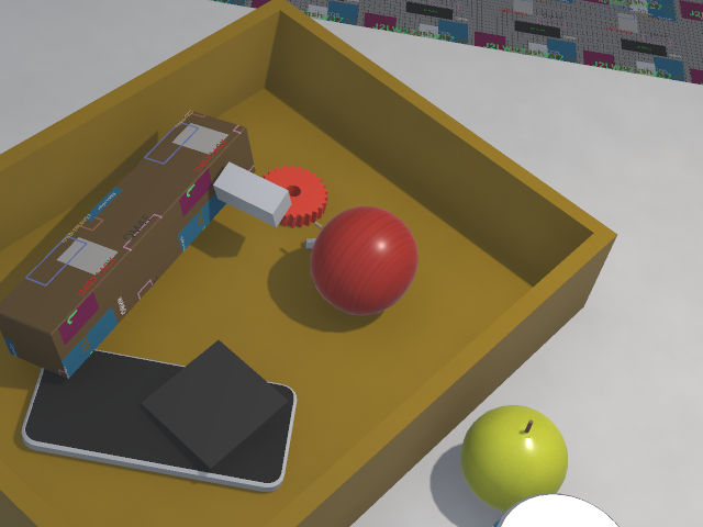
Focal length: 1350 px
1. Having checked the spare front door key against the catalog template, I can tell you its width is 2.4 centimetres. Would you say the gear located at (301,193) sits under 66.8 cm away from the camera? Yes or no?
no
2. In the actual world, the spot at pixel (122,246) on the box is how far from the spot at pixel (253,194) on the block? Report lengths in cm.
9.3
